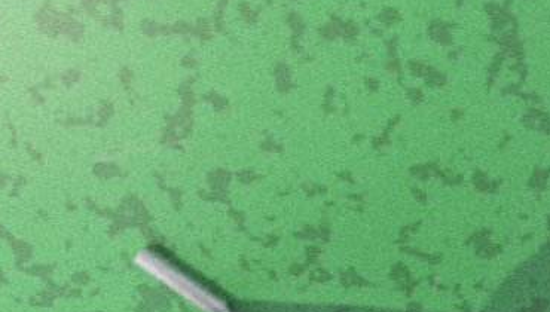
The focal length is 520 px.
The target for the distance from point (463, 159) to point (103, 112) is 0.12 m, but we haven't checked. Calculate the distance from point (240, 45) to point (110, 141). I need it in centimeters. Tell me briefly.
Approximately 4.3 cm.
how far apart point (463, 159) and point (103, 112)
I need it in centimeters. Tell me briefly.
Roughly 9 cm.
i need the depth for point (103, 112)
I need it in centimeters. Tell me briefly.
Approximately 13.4 cm.
